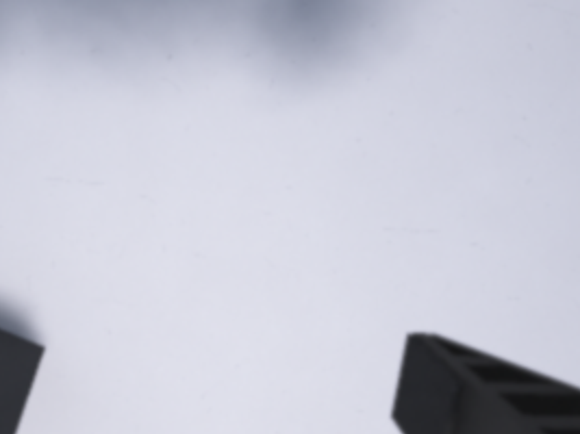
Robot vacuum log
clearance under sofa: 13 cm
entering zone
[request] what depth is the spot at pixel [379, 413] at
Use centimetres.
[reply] approximately 28.2 cm
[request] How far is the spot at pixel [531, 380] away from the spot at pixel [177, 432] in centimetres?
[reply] approximately 21.1 cm
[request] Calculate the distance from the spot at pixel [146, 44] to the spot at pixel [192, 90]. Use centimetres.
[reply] approximately 2.6 cm
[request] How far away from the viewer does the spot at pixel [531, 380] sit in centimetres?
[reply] approximately 8.8 cm
